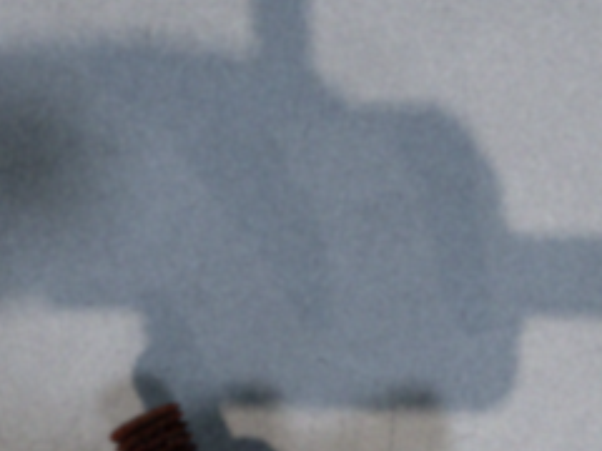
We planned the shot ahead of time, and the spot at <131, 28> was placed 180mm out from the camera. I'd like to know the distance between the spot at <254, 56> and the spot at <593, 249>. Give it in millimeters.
The 3D distance between the spot at <254, 56> and the spot at <593, 249> comes to 101mm.
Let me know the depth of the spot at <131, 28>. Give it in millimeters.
In camera coordinates, the spot at <131, 28> has a depth of 180mm.
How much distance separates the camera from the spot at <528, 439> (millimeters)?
The spot at <528, 439> sits 132mm from the camera.
